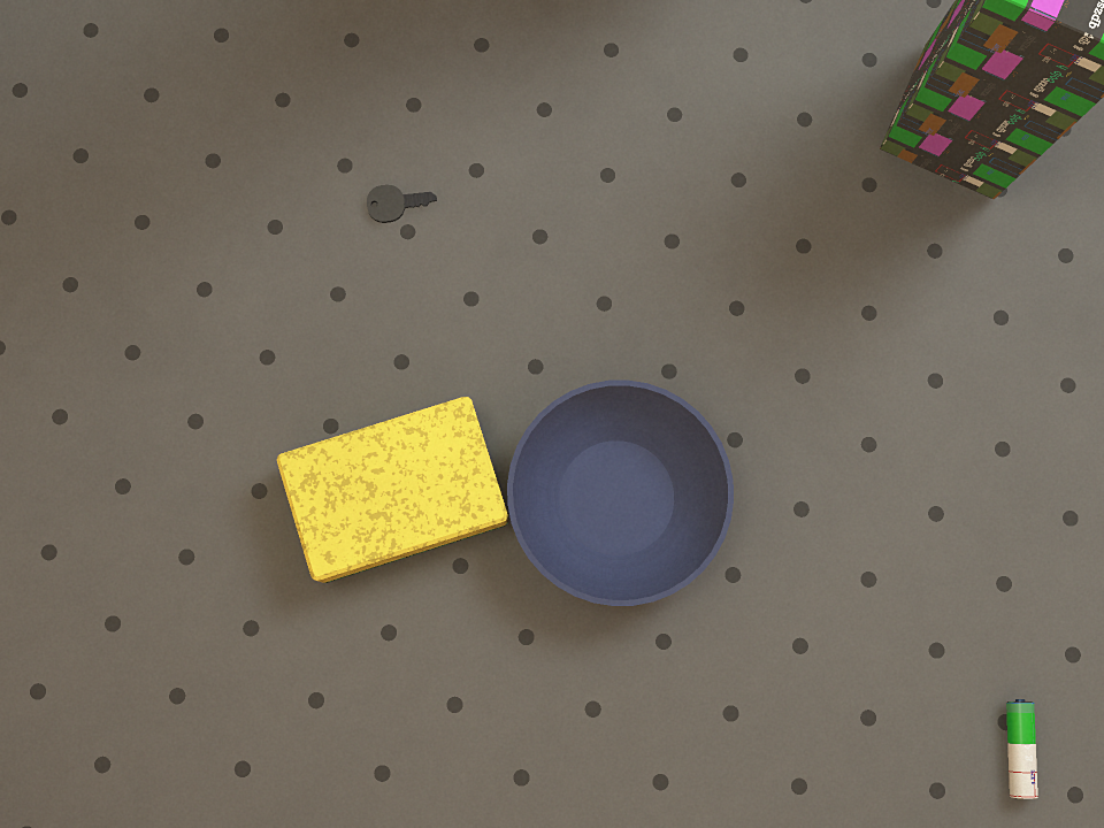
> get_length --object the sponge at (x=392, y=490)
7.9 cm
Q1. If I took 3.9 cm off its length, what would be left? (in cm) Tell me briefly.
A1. That comes to 4 cm.

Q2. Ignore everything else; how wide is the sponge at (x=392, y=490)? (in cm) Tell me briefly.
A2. The true width of the sponge at (x=392, y=490) is 5.3 cm.

